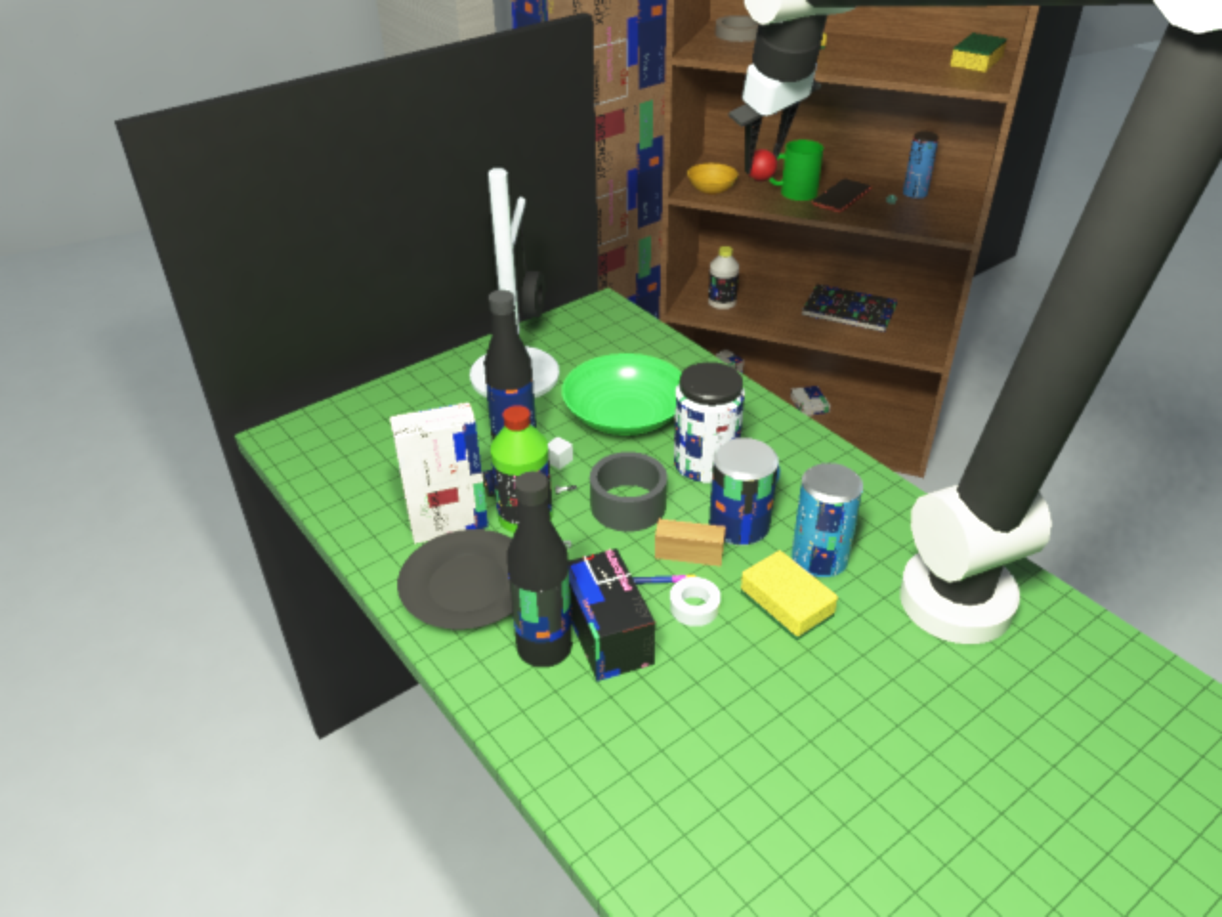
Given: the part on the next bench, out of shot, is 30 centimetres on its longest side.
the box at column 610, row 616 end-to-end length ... 13 centimetres
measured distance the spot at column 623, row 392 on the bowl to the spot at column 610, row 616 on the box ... 48 centimetres
